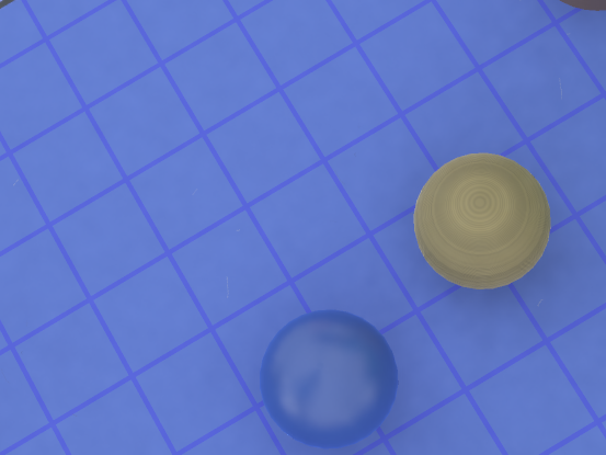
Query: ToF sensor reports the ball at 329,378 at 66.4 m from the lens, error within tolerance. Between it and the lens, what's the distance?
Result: 66.4 m can't be right. It looks like about 66.4 centimeters.
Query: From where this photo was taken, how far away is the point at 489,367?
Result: 71.3 centimeters
